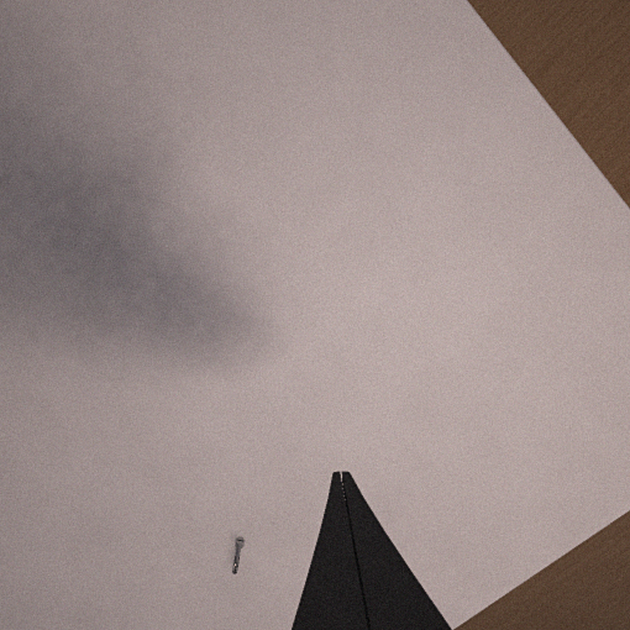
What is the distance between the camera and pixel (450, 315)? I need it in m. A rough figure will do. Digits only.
0.23
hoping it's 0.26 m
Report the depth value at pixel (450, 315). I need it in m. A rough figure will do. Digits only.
0.23
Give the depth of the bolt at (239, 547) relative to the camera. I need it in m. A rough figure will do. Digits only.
0.27
